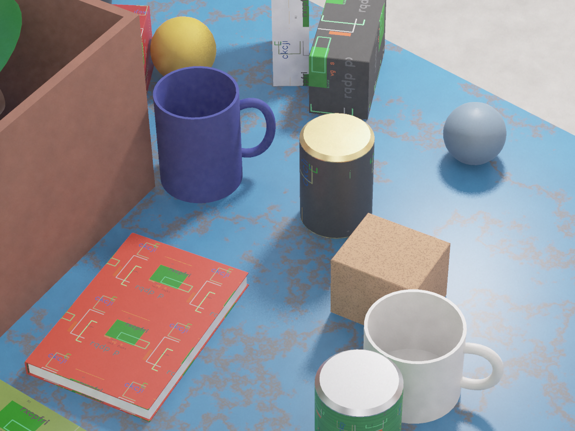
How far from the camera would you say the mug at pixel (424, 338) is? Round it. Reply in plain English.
It's roughly 1.4m from the lens.

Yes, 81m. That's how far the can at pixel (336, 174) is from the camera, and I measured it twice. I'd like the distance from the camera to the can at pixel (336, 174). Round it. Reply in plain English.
I think there's been a mix-up: it looks like 1.5m, not 81m.

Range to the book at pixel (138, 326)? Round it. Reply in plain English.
It's roughly 1.5m from the lens.

